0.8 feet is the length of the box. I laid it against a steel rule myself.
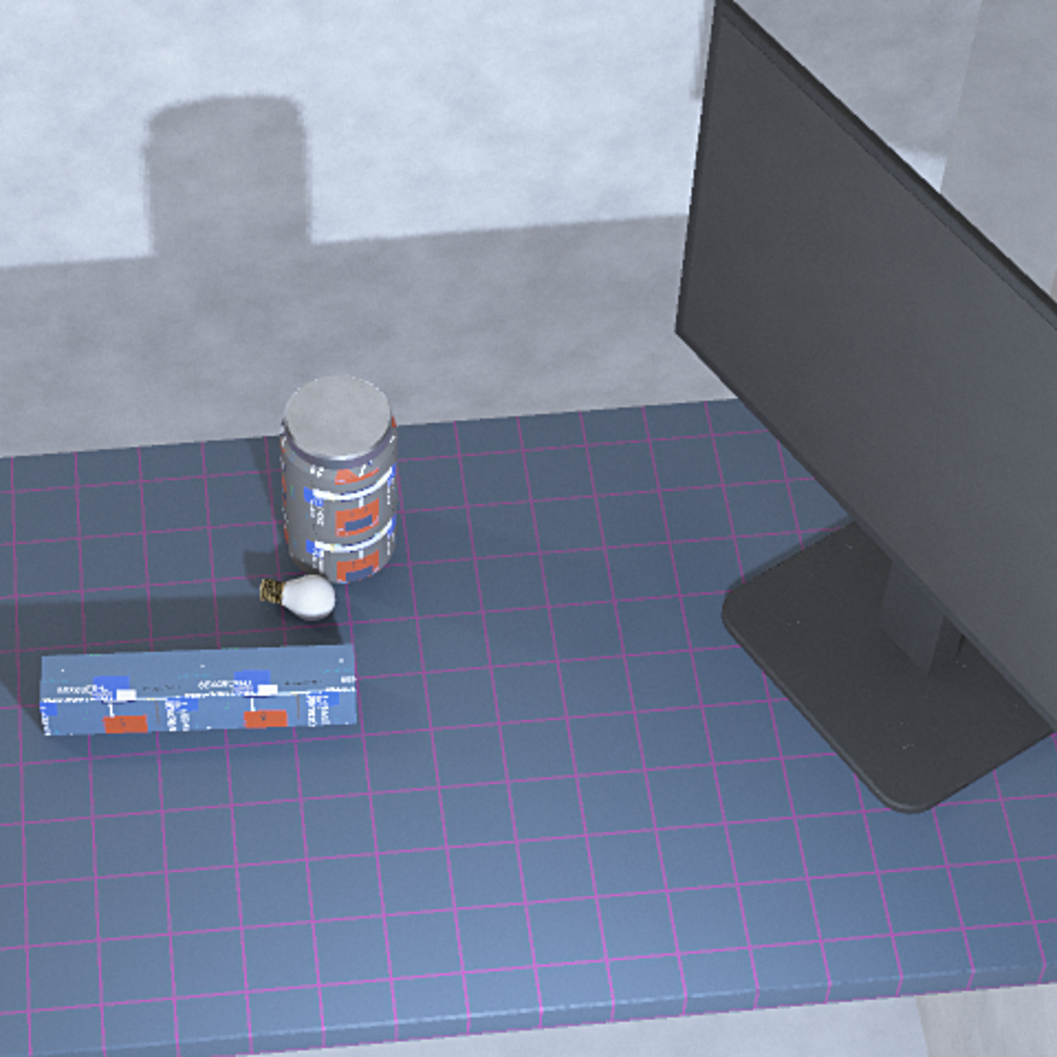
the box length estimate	0.8 feet.
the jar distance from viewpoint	7.4 feet.
